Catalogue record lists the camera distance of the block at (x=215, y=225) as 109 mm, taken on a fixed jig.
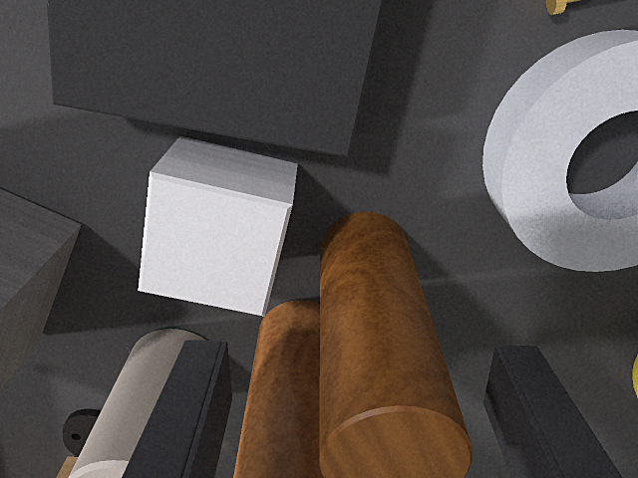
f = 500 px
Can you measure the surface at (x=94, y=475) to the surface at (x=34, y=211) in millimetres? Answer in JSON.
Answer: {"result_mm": 68}
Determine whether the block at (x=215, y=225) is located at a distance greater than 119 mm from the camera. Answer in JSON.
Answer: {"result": false}
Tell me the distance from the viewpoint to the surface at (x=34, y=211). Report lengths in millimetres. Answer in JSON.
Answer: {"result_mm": 133}
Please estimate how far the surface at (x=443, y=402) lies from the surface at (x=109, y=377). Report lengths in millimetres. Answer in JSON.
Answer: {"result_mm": 126}
